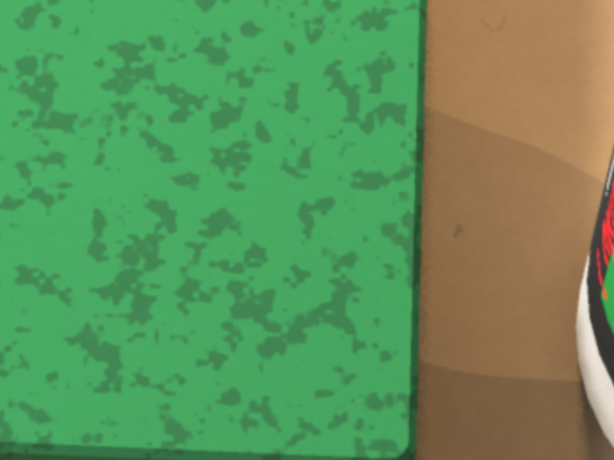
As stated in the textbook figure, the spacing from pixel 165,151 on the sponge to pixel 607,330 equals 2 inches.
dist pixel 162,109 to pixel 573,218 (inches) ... 2
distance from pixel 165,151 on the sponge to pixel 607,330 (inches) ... 2
